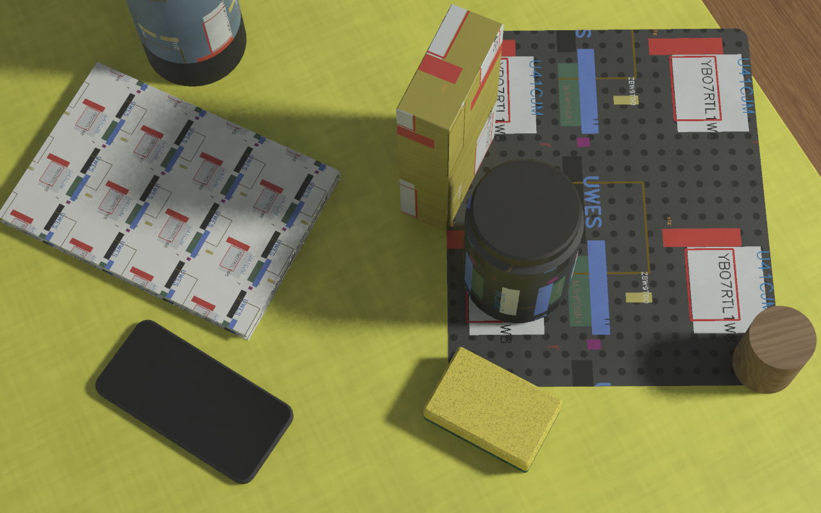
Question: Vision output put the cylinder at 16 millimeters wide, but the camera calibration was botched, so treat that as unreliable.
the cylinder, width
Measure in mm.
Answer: 48 millimeters

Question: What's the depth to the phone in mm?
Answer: 1111 millimeters

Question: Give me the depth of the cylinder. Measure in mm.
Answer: 1060 millimeters

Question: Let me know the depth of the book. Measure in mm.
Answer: 1170 millimeters

